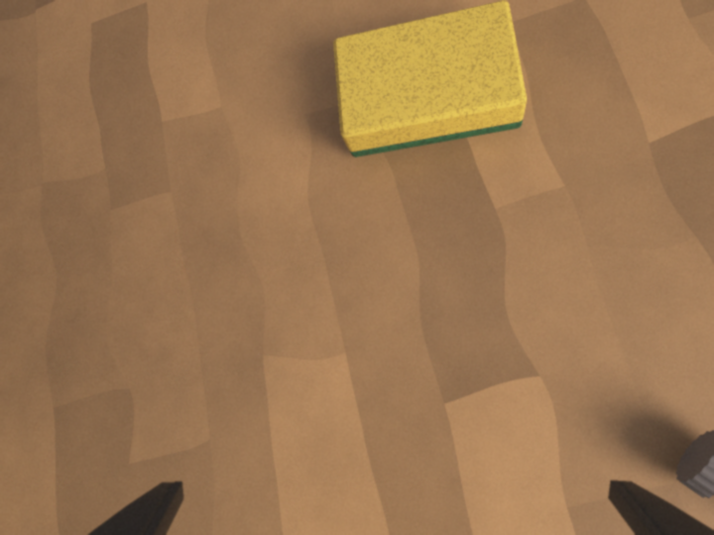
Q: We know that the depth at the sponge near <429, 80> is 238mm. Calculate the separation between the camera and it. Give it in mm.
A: The sponge near <429, 80> has a depth from the camera of 238mm.
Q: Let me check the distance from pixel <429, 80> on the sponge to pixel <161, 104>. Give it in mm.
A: As the crow flies, pixel <429, 80> on the sponge to pixel <161, 104> is 166mm.
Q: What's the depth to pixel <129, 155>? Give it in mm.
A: In camera coordinates, pixel <129, 155> has a depth of 299mm.
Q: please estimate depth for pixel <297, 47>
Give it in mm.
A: The camera sees pixel <297, 47> at a depth of 290mm.
